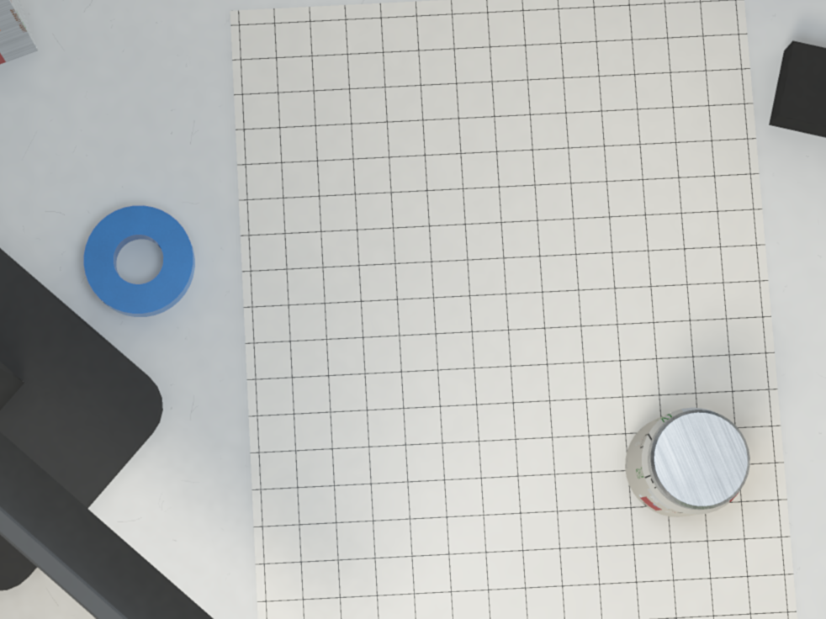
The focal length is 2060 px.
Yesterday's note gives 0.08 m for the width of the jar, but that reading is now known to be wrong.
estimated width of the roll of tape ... 0.07 m
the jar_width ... 0.06 m
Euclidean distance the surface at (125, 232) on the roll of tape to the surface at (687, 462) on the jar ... 0.38 m
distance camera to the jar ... 1.21 m
